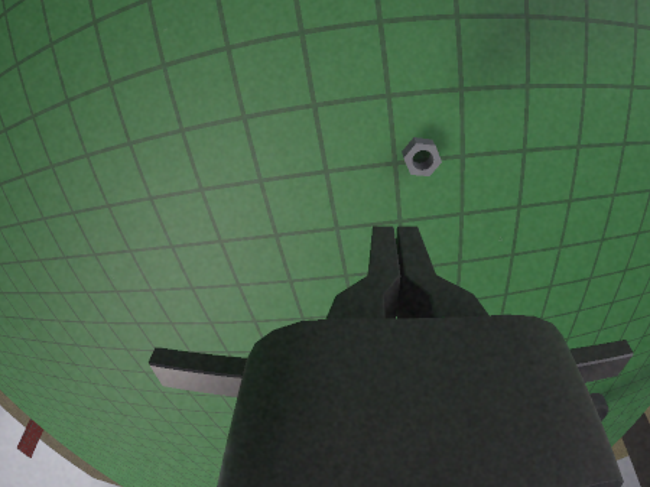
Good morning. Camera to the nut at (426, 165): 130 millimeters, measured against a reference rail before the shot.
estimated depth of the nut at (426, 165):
130 millimeters
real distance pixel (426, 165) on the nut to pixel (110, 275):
171 millimeters
